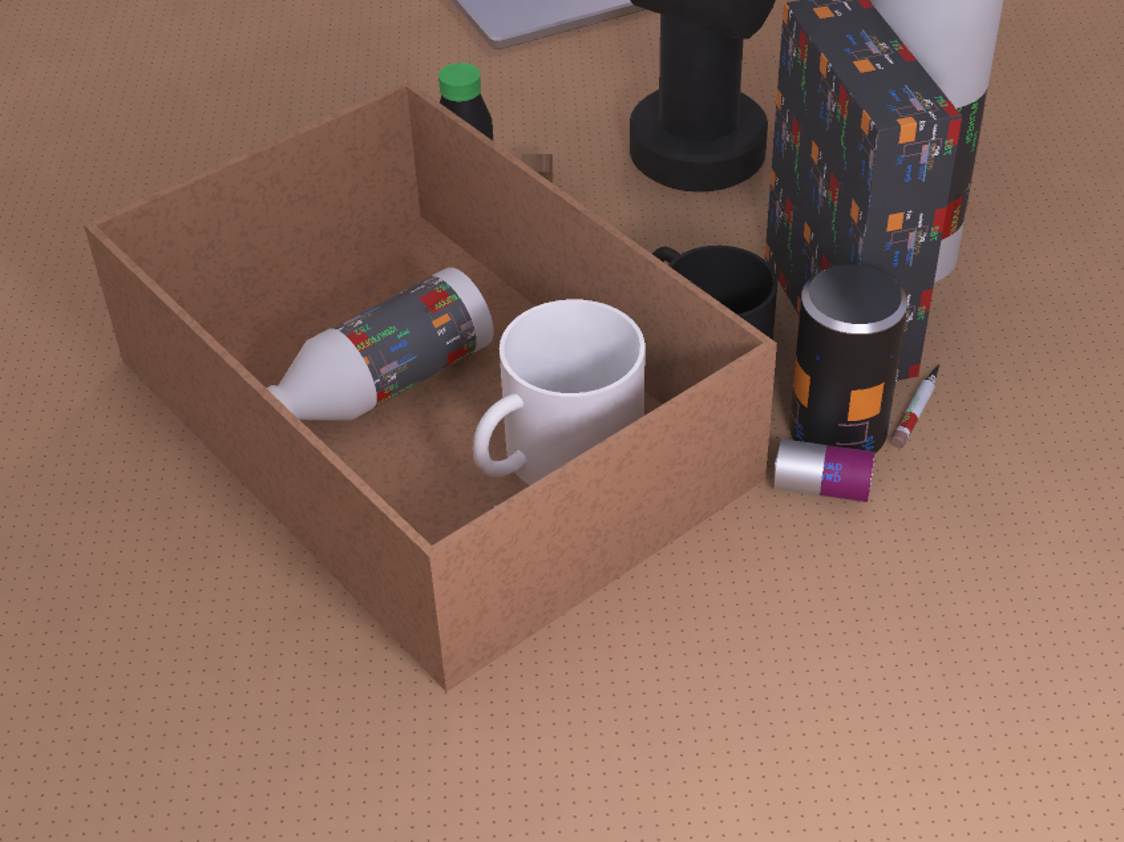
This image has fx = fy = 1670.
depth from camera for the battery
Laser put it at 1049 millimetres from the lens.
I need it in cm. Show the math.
Depth ≈ 104.9 cm (as stated)
So the depth is 104.9 cm.
